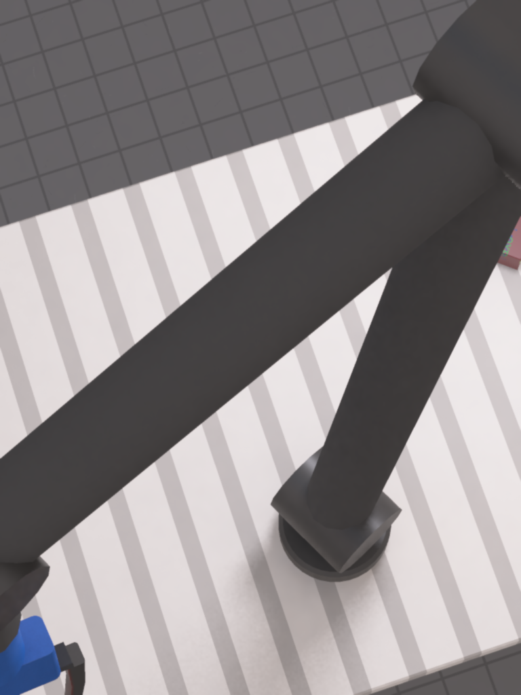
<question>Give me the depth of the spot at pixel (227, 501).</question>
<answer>1.76 m</answer>
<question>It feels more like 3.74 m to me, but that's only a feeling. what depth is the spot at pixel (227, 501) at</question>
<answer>1.76 m</answer>
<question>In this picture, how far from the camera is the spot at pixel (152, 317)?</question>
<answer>1.8 m</answer>
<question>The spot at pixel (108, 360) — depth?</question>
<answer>1.79 m</answer>
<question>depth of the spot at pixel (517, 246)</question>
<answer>1.78 m</answer>
